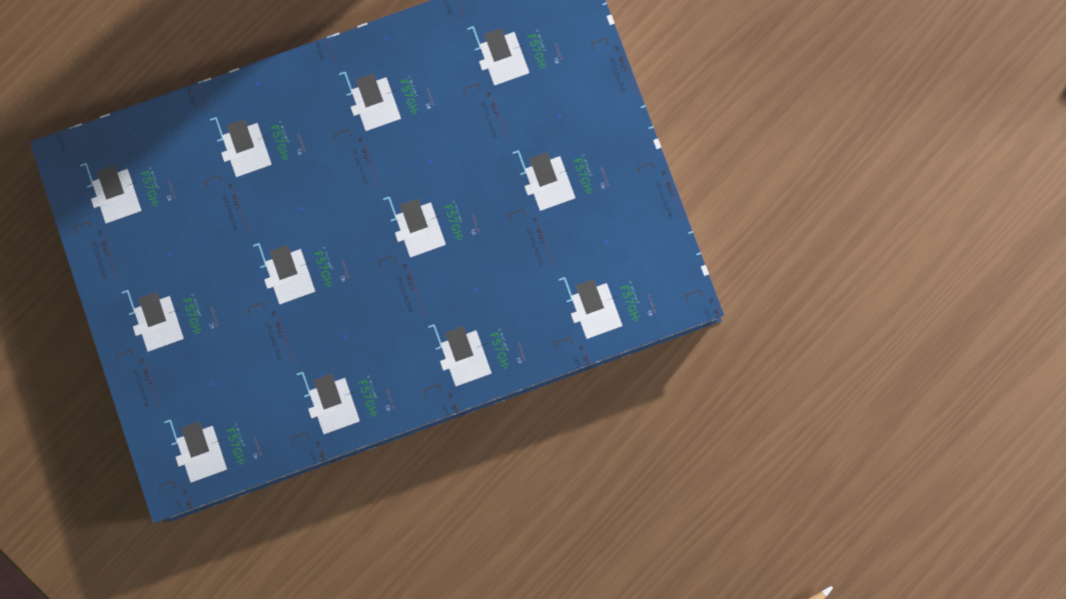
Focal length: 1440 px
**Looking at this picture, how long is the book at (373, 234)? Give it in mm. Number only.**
241

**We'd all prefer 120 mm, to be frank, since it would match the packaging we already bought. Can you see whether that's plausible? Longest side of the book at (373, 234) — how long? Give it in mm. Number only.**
241

